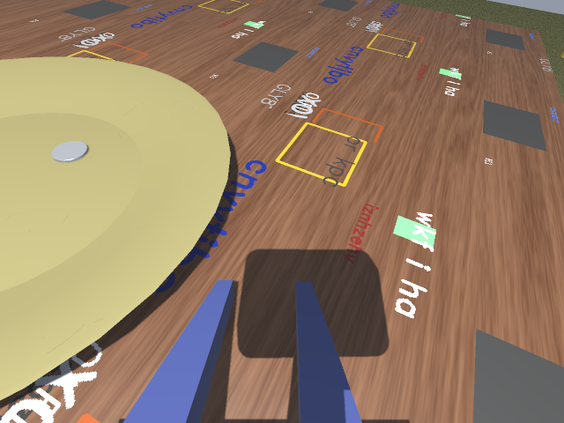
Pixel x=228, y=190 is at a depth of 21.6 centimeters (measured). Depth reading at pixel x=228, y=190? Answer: 21.6 centimeters
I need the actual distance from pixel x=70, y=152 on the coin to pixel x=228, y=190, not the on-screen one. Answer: 12.4 centimeters
